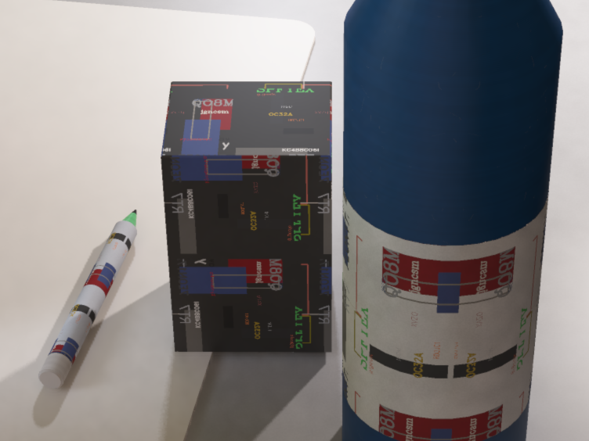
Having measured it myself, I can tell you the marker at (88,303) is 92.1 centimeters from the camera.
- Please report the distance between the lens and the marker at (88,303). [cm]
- 92.1 centimetres
